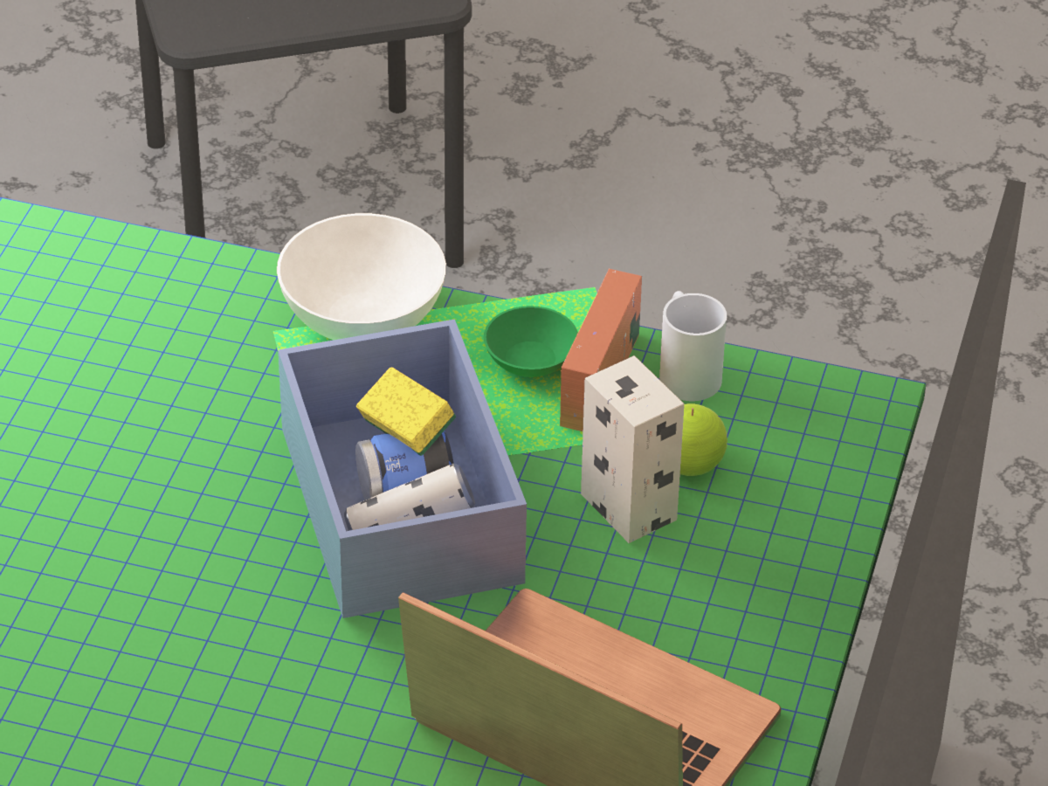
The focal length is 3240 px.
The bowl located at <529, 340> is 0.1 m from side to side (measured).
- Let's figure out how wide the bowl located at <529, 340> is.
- 0.1 m
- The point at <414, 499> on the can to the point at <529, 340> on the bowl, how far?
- 0.38 m
